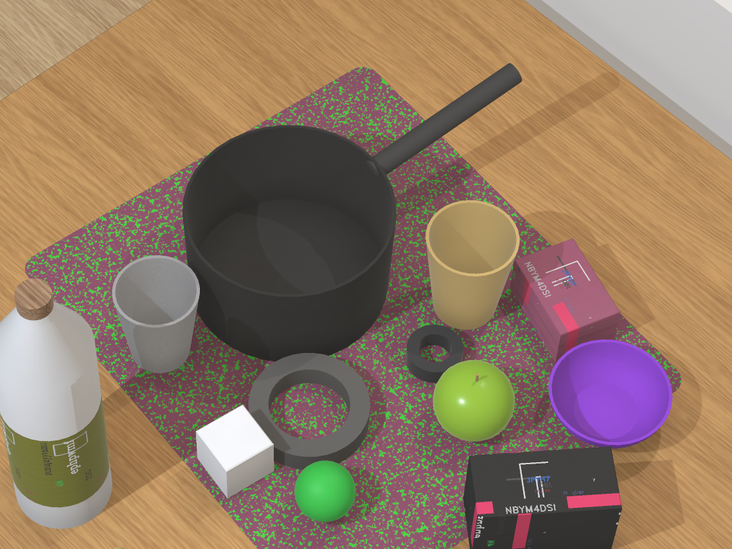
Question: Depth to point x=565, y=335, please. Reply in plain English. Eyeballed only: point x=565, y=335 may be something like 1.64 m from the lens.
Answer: Looks like 2.07 m.

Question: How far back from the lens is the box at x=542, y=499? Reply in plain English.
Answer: About 1.93 m from the camera.

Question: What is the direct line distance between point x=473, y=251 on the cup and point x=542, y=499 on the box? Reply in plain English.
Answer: Approximately 0.3 m.

